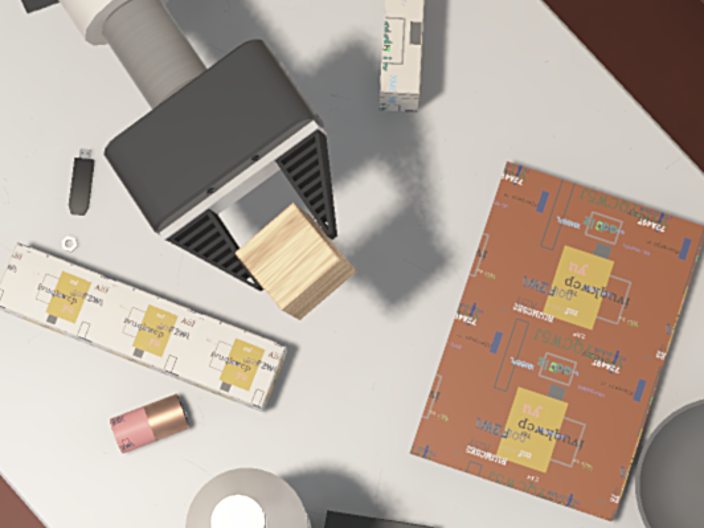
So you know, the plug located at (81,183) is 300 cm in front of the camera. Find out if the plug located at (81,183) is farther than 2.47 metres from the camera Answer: Yes.
